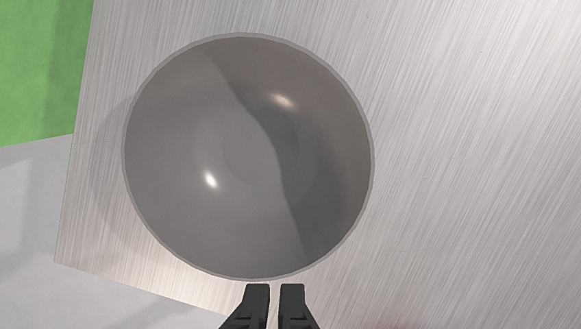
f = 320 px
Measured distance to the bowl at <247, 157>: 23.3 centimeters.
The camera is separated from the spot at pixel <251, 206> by 23.5 centimeters.
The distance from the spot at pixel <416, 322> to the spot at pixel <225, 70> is 24.7 centimeters.
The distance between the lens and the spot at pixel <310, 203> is 22.3 centimeters.
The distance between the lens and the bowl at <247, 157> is 23.3 centimeters.
